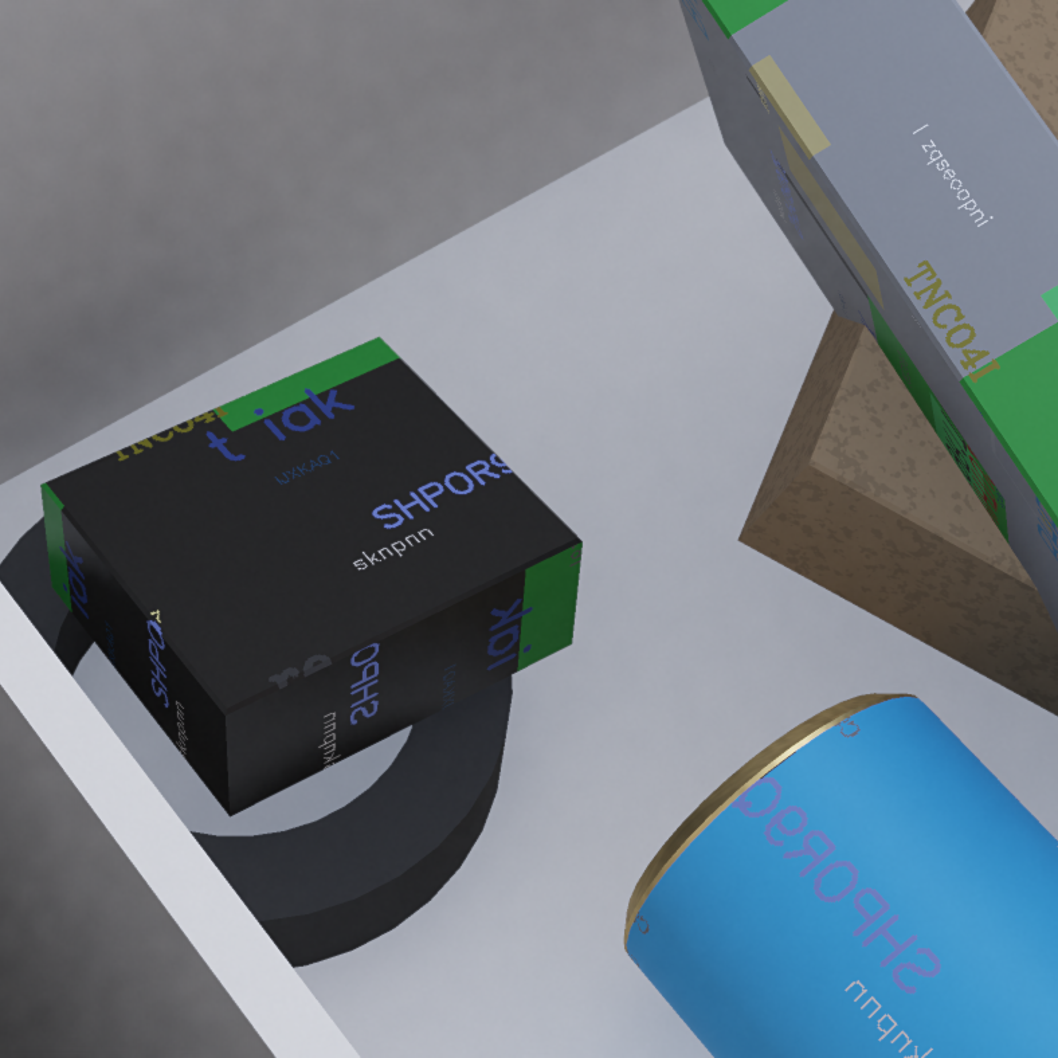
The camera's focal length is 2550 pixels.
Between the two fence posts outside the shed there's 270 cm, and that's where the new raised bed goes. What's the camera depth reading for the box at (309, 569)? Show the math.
Real size ≈ 8.8 cm
Edge pixels: (110, 663), (506, 464)
Size in pixels = √((506 - 110)² + (663 - 464)²) = 443 px
Depth = focal length × real size / size in pixels = 2550 × 8.8 / 443 = 50.7 cm
